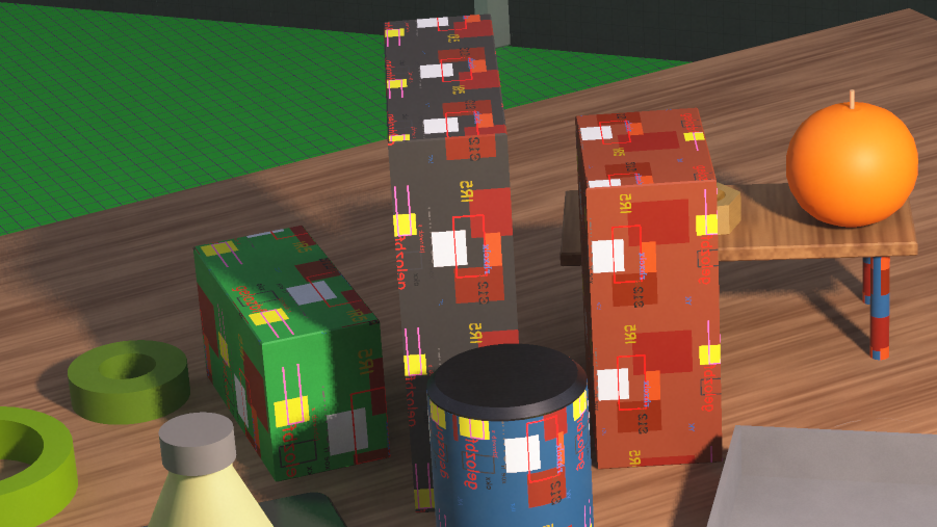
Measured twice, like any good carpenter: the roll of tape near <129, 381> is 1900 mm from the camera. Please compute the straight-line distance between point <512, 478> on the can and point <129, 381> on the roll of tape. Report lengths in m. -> 0.39 m.
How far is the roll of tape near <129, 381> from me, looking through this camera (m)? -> 1.9 m.
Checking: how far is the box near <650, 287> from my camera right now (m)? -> 1.73 m.
